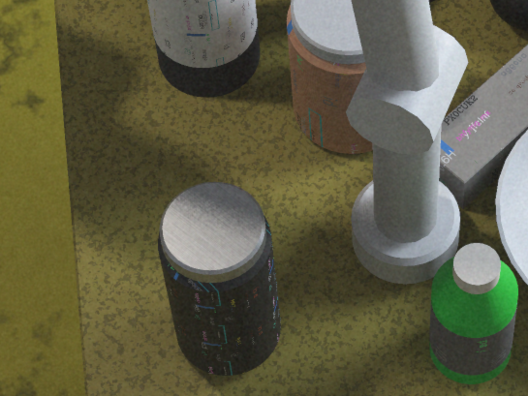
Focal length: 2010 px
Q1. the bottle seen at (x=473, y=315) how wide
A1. 0.05 meters.

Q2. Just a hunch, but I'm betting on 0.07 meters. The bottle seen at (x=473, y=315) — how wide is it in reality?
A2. 0.05 meters.

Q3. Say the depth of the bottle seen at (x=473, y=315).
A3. 1.28 meters.

